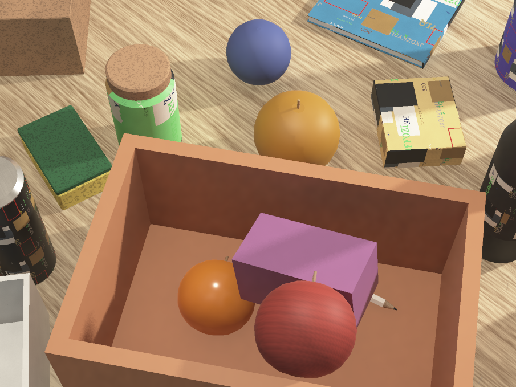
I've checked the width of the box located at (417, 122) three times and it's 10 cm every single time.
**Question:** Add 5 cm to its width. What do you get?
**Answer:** 15 cm

